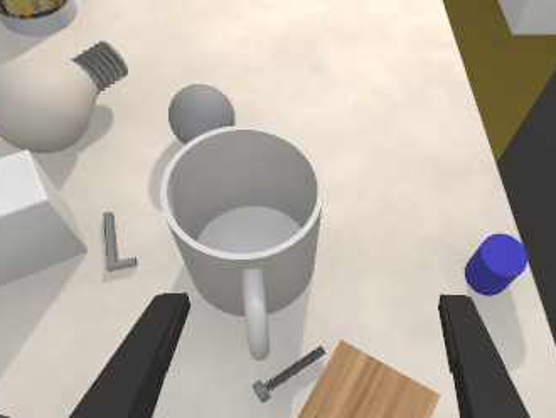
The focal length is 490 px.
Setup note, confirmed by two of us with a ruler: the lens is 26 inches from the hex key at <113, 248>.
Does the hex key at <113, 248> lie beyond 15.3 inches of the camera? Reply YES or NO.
YES
